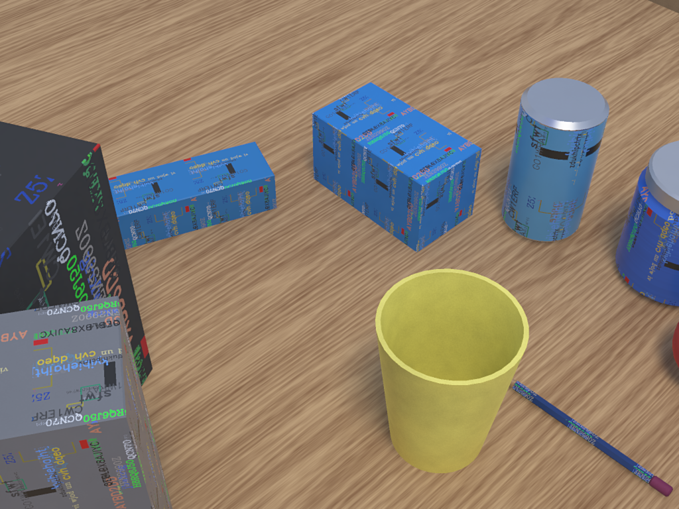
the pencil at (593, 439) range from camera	23.5 in
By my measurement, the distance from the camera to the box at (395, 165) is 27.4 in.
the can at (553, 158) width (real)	2.5 in
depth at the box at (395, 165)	27.4 in
